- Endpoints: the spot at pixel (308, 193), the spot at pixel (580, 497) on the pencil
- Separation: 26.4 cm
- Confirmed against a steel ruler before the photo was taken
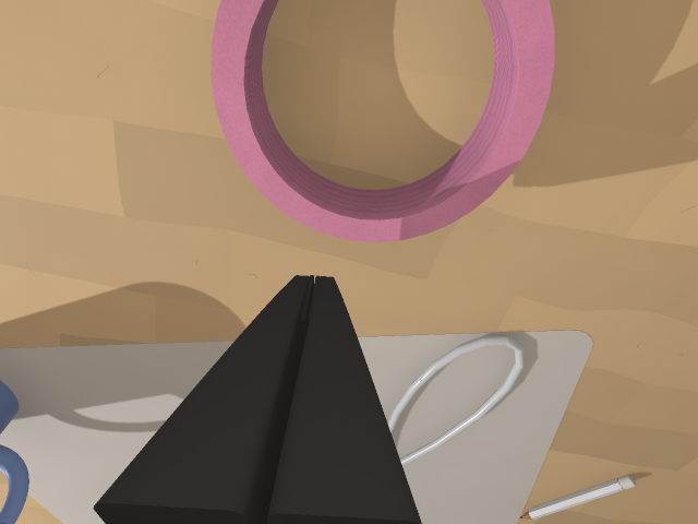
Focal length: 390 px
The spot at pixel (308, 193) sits 11.2 cm from the camera.
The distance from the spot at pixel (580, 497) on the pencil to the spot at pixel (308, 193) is 26.4 cm.
